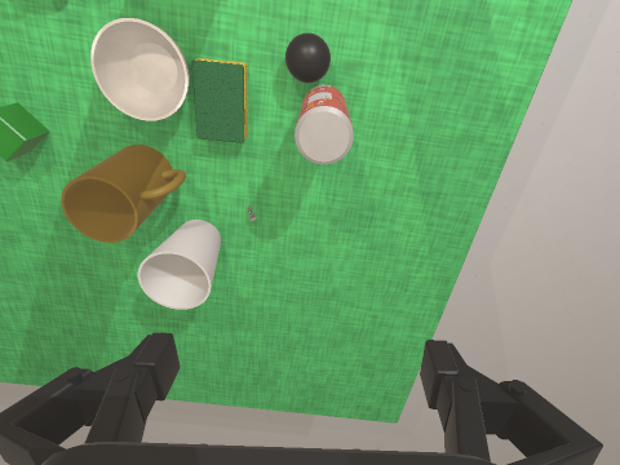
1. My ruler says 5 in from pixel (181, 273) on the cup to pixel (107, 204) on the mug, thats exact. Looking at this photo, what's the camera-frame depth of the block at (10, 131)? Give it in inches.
17 in
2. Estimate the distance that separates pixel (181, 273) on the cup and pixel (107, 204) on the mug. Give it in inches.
5 in
